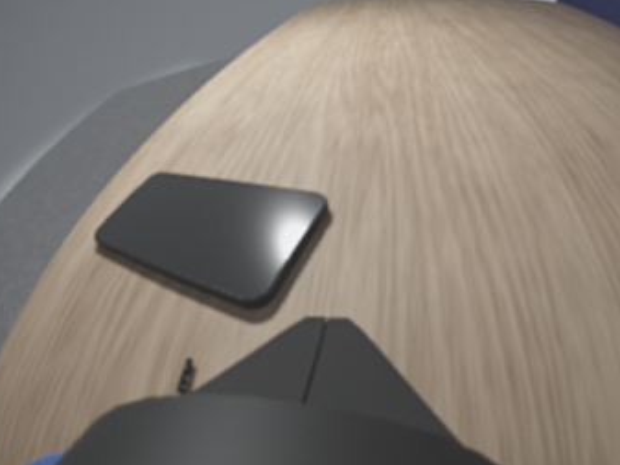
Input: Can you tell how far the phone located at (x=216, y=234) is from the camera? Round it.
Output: 18 cm
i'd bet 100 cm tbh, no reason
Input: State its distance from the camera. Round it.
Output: 18 cm
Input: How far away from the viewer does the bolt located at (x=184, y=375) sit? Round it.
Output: 13 cm
